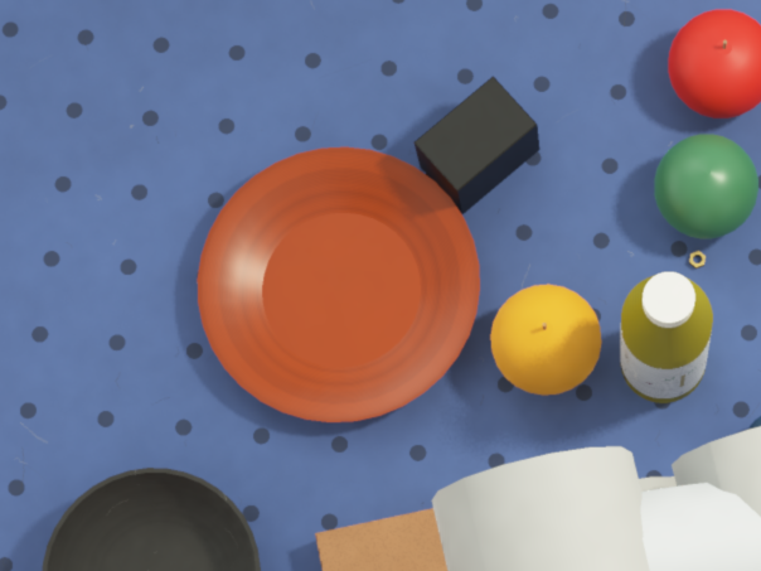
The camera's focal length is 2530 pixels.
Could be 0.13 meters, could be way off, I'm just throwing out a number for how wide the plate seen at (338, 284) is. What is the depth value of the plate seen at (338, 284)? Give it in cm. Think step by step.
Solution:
Real size ≈ 18.0 cm
Edge pixels: (198, 284), (479, 284)
Apparent size = 479 - 198 = 281 px
Depth = focal length · real size / apparent size = 2530 · 18.0 / 281 = 162.1 cm
